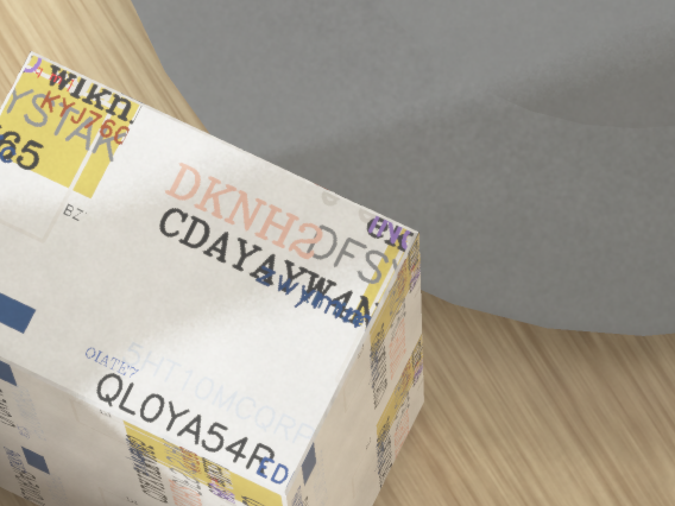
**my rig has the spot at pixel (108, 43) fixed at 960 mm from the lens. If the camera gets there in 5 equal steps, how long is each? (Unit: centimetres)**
19.2 cm

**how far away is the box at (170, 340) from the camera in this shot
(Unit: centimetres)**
81.8 cm

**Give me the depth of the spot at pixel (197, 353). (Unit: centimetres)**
81.7 cm

